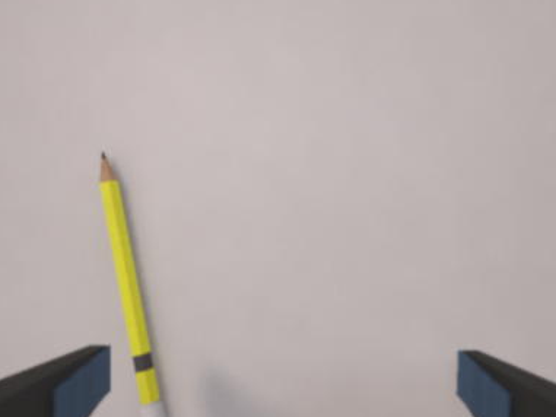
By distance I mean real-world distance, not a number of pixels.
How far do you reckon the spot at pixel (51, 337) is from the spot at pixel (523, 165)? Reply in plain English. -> Between the spot at pixel (51, 337) and the spot at pixel (523, 165), the distance is 18.6 cm.
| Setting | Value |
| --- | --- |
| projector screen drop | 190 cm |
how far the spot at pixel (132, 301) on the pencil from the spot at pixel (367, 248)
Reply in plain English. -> The straight-line distance between the spot at pixel (132, 301) on the pencil and the spot at pixel (367, 248) is 8.7 cm.
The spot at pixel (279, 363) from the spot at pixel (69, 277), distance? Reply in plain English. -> Measured point to point, the spot at pixel (279, 363) and the spot at pixel (69, 277) are 8.8 cm apart.
